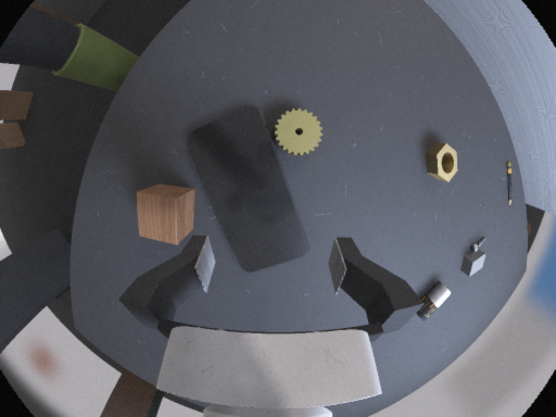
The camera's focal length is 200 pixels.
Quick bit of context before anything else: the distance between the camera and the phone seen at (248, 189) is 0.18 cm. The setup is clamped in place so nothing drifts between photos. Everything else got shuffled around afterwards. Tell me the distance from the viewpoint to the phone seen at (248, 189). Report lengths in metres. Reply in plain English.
0.18 cm can't be right. It looks like about 0.18 m.

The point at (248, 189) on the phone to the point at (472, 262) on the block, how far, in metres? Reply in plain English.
That's roughly 0.356 m.

